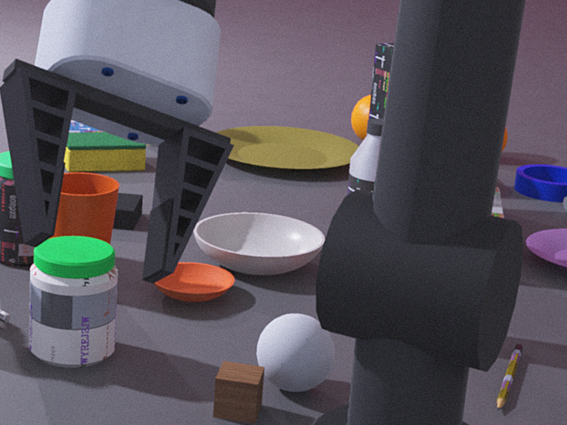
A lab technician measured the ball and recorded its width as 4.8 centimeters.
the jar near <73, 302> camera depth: 81 centimeters
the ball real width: 4.8 centimeters
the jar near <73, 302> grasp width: 5.6 centimeters
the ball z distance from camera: 78.3 centimeters
